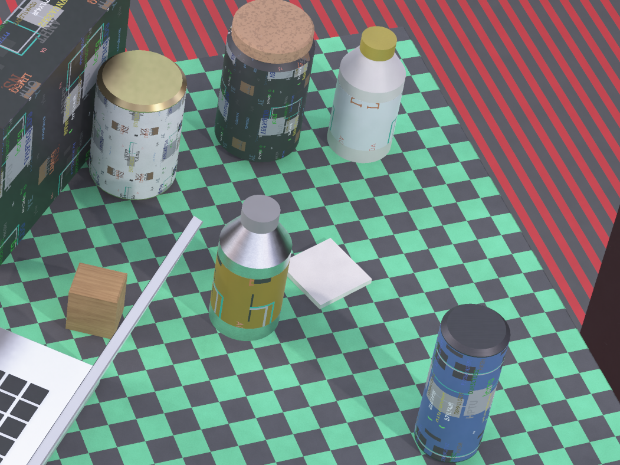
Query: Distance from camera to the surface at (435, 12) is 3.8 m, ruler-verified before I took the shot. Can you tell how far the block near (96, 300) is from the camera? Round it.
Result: 2 m
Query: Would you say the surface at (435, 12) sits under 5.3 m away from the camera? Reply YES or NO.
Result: YES
